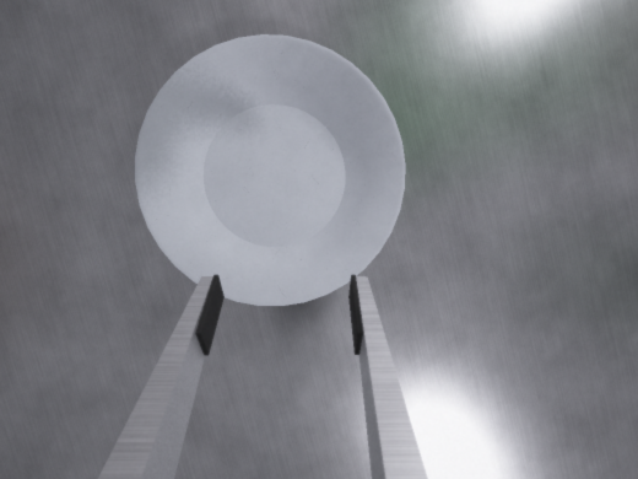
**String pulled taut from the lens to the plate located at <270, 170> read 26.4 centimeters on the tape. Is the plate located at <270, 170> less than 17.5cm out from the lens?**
no

